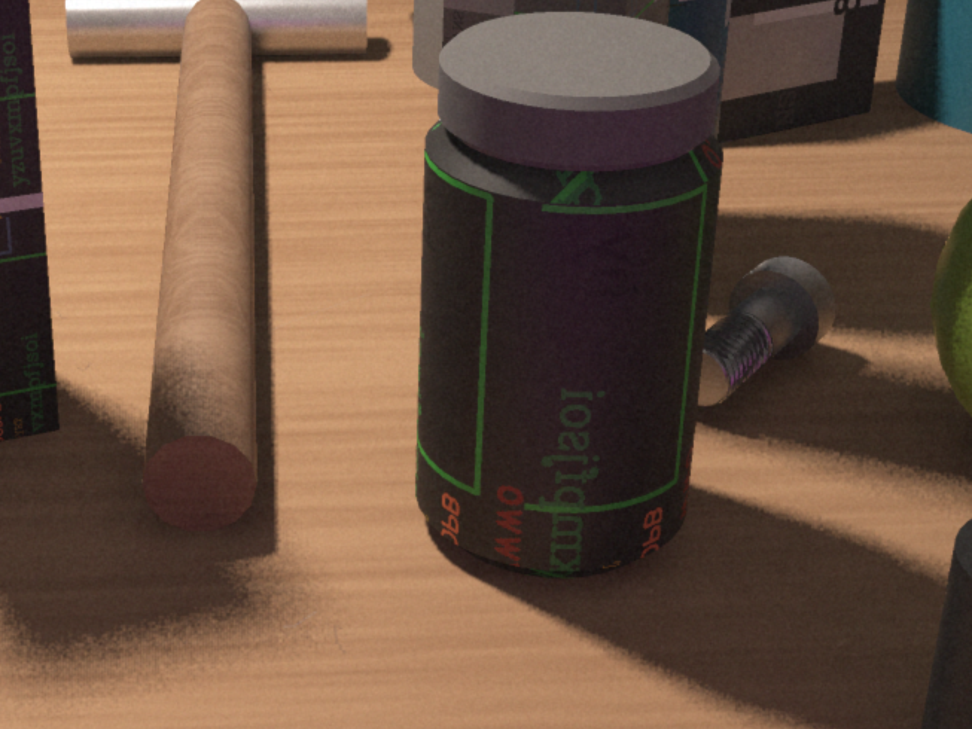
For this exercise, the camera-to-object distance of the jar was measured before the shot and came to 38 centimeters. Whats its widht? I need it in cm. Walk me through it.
Depth = 38.0 cm, as given
Edge pixels: (421, 290), (707, 299)
Span in the image = √((707 − 421)² + (299 − 290)²) = 286 px
Focal length ≈ 1870 px
Real span = depth × span in the image ÷ focal length = 38.0 × 286 ÷ 1870 = 5.8 cm
